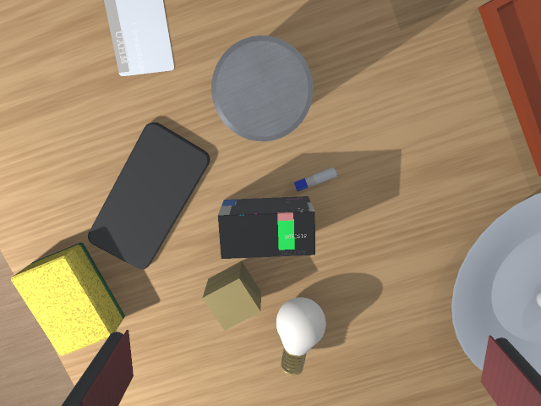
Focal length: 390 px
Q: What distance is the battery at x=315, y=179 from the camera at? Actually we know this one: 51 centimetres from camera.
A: 51 centimetres.
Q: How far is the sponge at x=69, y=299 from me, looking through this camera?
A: ~50.9 centimetres.
